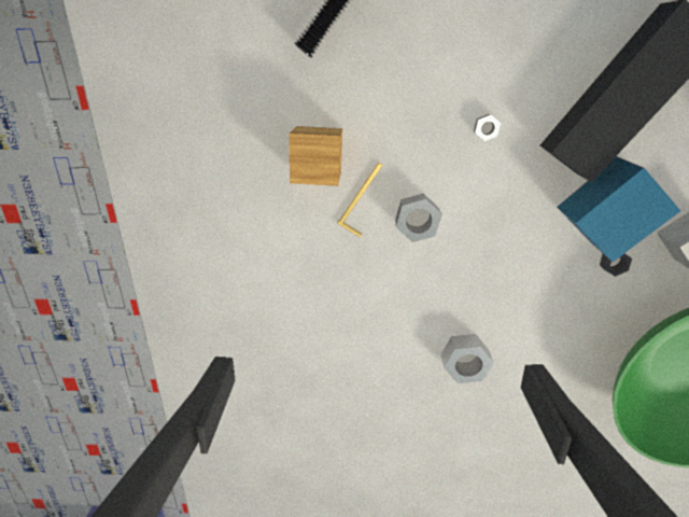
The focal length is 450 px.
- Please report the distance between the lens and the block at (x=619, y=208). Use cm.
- 31.8 centimetres
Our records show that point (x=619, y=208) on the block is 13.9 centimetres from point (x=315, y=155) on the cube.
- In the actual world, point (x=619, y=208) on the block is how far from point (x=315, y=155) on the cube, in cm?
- 13.9 centimetres
